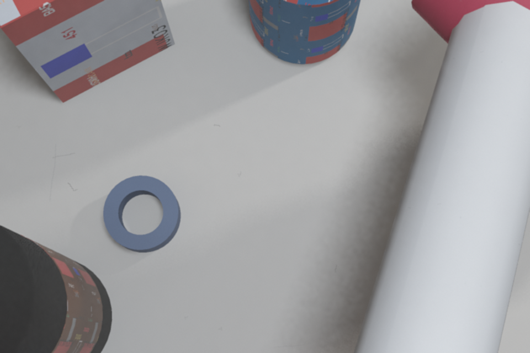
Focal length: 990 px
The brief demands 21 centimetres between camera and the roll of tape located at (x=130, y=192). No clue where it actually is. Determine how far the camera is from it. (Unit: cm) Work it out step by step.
Real size ≈ 5.5 cm
Opposite edges: (115, 186), (169, 241)
Size in the image = √((169 − 115)² + (241 − 186)²) = 77 px
Depth = focal length × real size ÷ size in the image = 990 × 5.5 ÷ 77 = 70.7 cm
